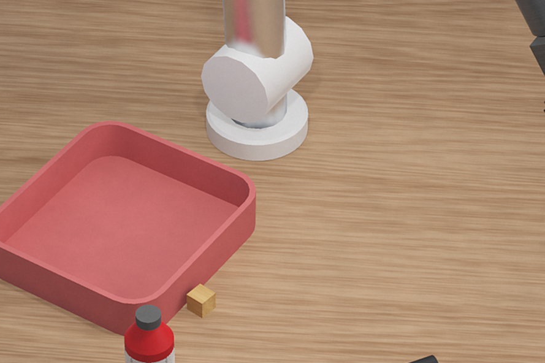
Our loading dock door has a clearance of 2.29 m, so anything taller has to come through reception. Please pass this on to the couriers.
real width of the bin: 0.27 m
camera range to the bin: 3.08 m
